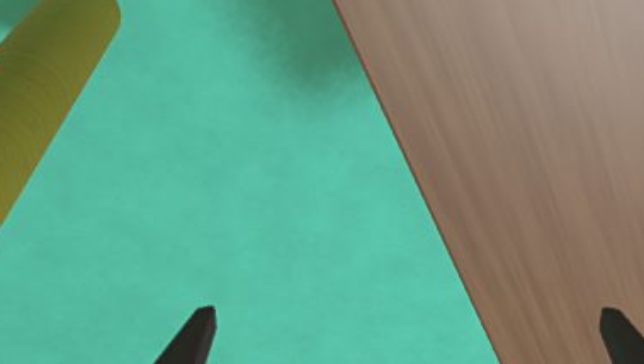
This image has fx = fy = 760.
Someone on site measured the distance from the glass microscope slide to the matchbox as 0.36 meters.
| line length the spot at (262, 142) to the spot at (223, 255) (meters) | 0.21 |
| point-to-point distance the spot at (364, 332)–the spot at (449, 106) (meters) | 0.981 |
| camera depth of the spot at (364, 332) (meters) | 1.266 |
